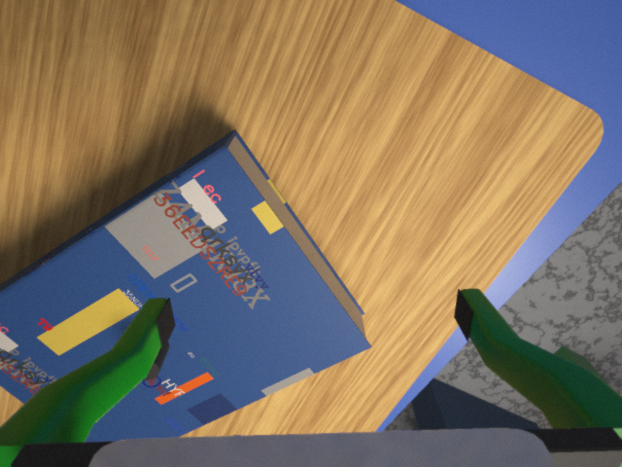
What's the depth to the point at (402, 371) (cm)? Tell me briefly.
The distance between the lens and the point at (402, 371) is 32.2 cm.
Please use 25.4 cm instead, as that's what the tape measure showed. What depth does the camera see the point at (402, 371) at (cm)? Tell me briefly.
Measured from the camera, the point at (402, 371) is 25.4 cm away.
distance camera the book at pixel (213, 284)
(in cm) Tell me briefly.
The depth of the book at pixel (213, 284) is 19 cm.
